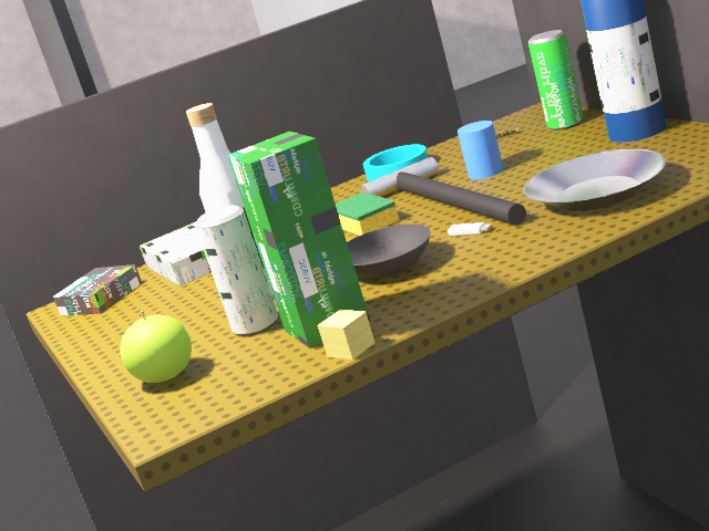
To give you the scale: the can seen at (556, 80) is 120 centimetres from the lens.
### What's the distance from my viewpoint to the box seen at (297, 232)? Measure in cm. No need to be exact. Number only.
84

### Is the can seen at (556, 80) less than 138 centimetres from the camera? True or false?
True

